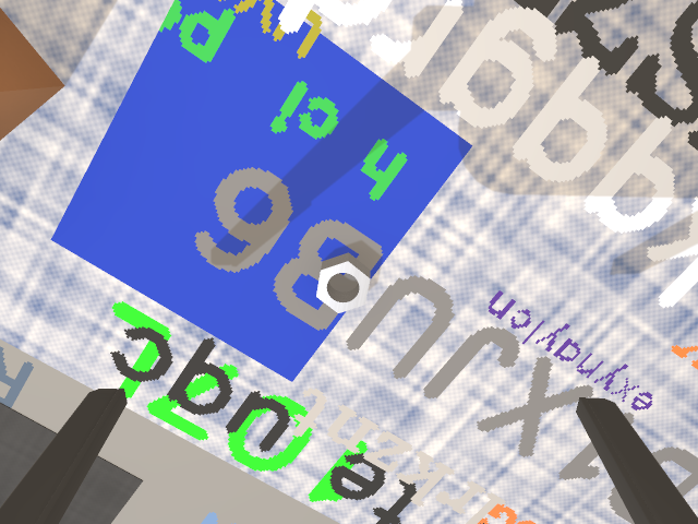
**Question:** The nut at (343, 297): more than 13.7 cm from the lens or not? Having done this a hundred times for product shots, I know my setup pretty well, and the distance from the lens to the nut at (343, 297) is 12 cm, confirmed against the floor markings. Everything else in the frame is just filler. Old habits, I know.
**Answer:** no

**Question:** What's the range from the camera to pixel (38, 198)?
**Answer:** roughly 11.6 cm

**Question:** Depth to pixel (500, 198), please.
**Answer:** roughly 11.5 cm

